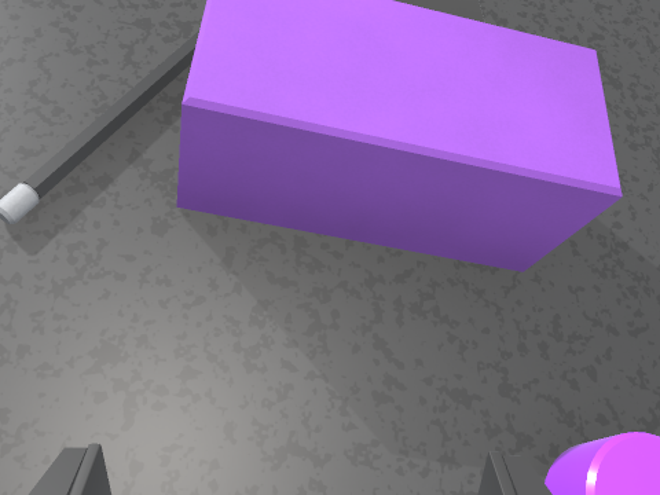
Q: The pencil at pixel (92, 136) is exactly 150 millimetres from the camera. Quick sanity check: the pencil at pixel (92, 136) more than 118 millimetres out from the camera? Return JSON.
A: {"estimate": true}
